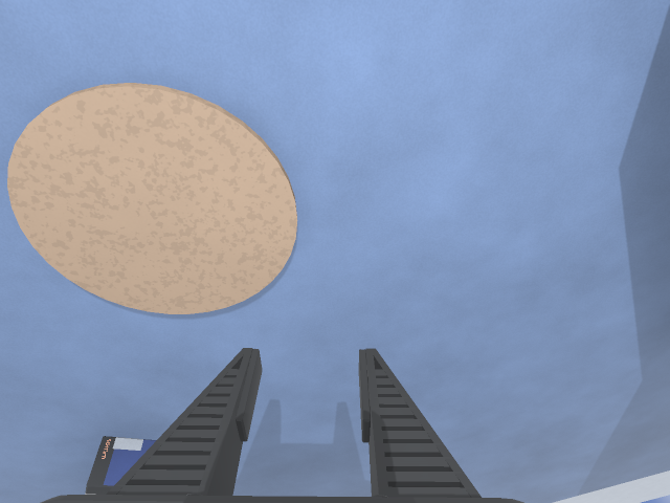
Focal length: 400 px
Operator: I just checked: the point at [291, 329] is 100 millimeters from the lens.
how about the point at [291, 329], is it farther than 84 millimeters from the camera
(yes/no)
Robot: yes
